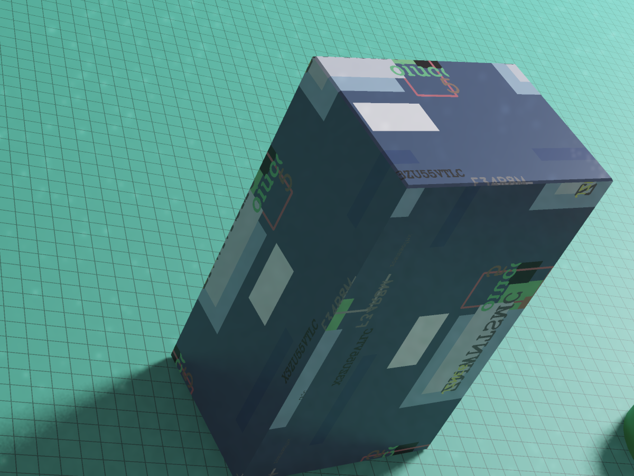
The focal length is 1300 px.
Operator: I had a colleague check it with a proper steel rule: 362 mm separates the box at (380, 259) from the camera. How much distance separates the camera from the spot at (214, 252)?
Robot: Roughly 501 mm
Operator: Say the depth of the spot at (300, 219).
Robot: Roughly 383 mm
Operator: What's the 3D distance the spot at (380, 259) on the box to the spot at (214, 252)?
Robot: Roughly 151 mm
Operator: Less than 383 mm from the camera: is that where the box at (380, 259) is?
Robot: Yes
